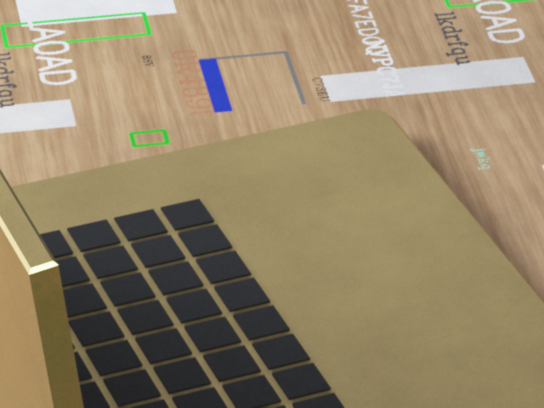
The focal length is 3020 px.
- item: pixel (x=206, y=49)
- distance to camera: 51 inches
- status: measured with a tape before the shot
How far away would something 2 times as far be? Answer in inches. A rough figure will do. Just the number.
102
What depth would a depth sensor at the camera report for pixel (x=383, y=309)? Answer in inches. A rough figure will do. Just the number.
44
